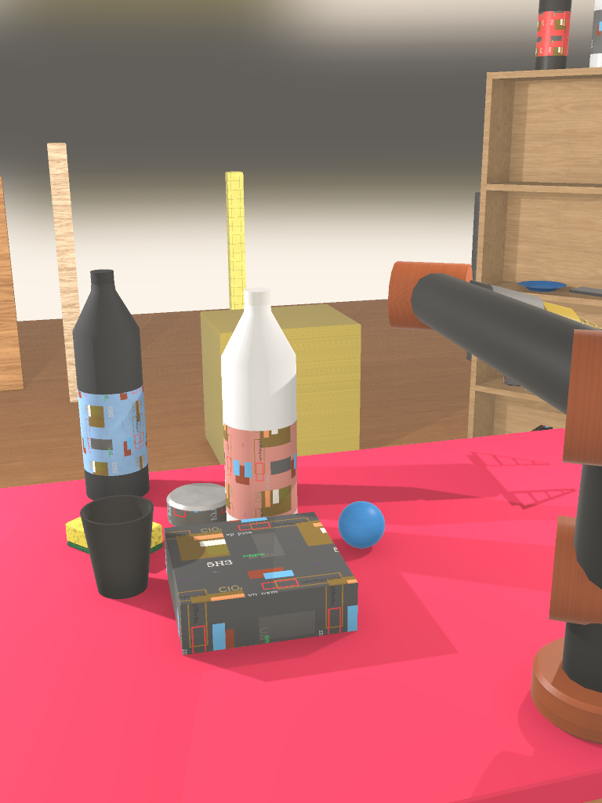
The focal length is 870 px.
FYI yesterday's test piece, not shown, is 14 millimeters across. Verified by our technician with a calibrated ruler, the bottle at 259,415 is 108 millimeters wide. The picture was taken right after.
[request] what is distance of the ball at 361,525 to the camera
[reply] 1301 millimeters
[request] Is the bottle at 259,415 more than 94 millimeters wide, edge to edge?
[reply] yes
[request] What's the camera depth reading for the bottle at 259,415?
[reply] 1262 millimeters
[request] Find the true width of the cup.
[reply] 83 millimeters
